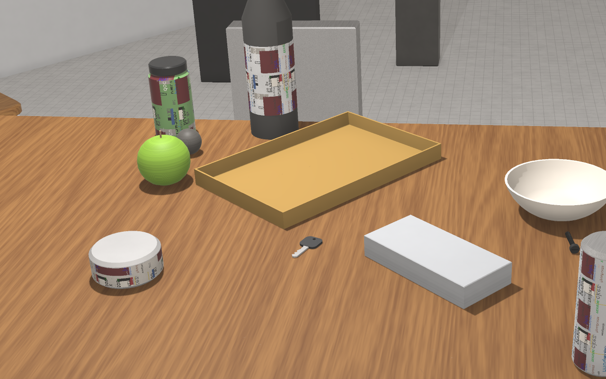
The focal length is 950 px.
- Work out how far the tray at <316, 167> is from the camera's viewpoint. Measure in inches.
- 54 in
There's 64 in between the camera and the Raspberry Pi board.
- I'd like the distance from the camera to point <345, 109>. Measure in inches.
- 98.5 in
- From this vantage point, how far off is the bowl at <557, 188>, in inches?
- 49.3 in
